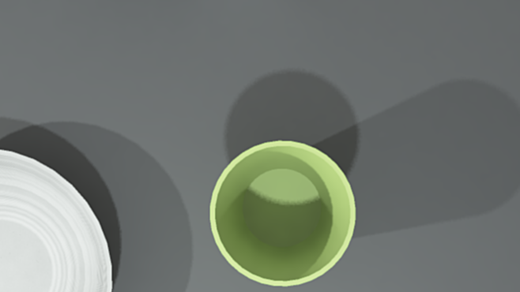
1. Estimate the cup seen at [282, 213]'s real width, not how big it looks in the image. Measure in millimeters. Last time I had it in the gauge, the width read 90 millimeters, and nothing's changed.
90
